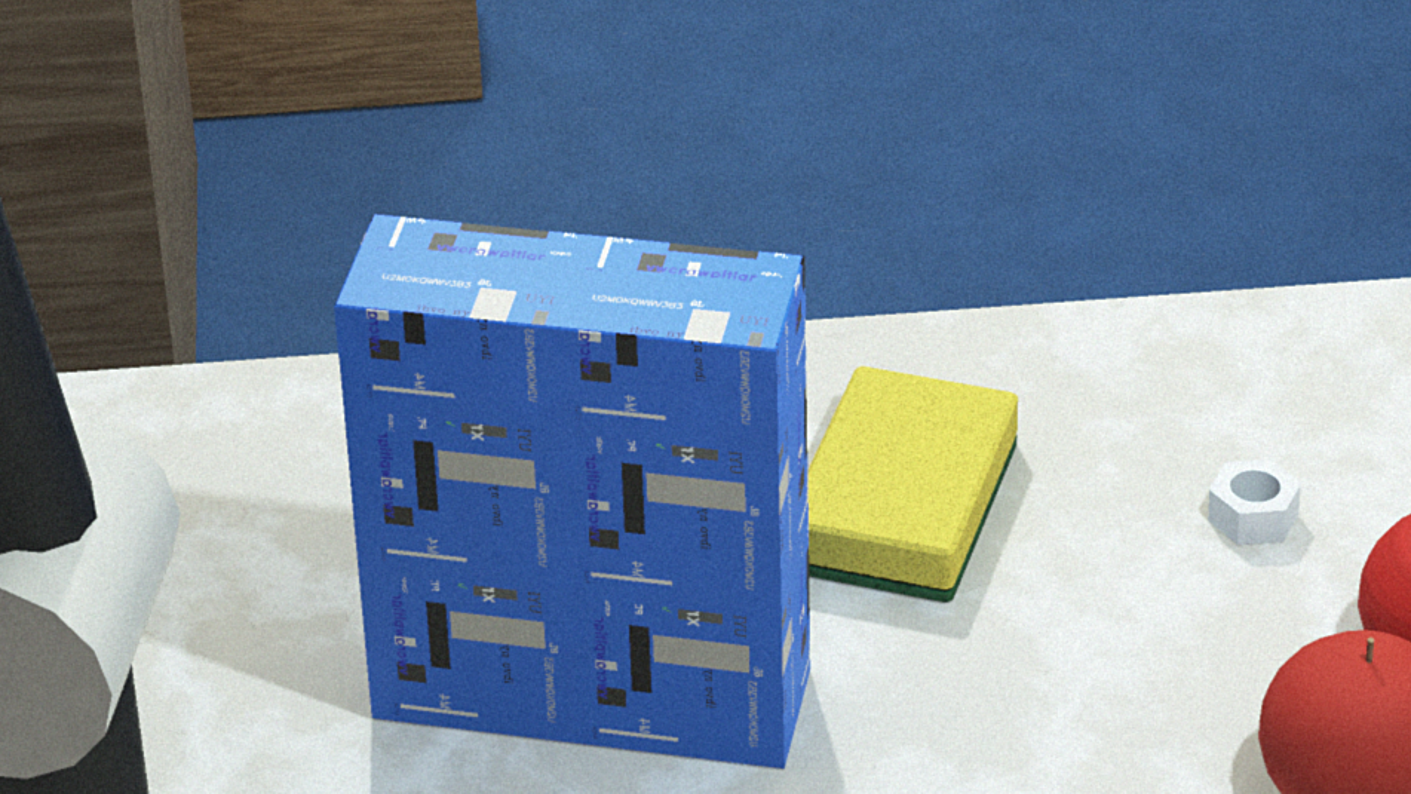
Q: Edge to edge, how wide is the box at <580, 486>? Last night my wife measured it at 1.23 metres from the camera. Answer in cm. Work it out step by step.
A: Depth ≈ 123.0 cm (given)
Opposite edges: (348, 469), (807, 513)
Size in pixels = √((807 - 348)² + (513 - 469)²) = 461 px
Focal length ≈ 4480 px
True size = depth · size in pixels / focal length = 123.0 · 461 / 4480 = 12.7 cm
